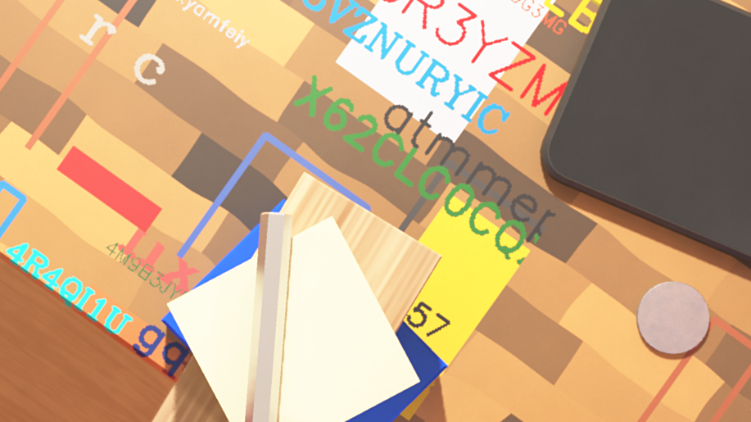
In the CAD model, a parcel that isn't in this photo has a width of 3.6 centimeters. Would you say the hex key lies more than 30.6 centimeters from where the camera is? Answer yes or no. Yes
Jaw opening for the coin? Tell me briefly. 2.5 centimeters or so.
